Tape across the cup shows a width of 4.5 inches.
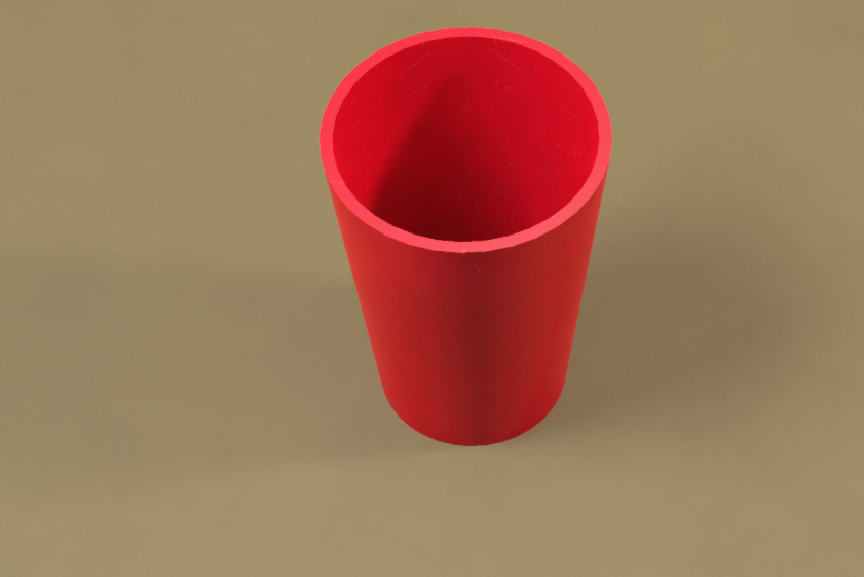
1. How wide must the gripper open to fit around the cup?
4.5 inches
